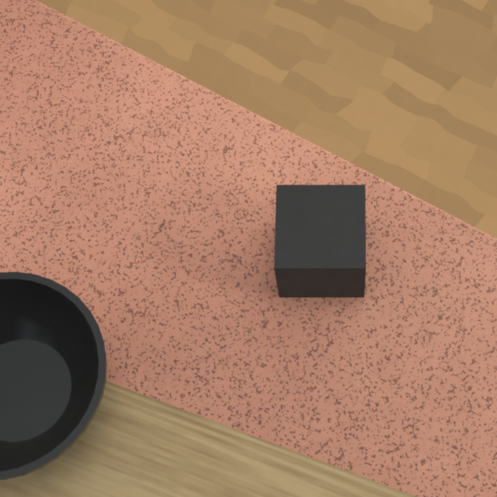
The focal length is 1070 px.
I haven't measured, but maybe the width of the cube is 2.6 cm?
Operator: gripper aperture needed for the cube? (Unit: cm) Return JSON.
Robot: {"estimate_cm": 3.7}
